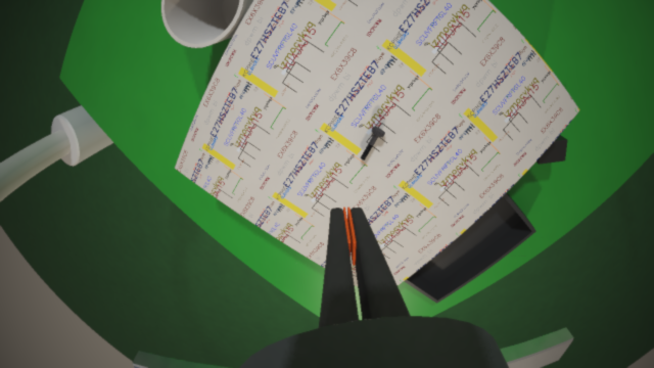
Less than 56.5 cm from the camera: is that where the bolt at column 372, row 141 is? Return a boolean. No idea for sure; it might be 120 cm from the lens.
true
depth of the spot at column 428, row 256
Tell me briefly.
Estimated at 24.2 cm.
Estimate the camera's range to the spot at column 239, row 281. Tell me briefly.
It's roughly 140.1 cm from the lens.
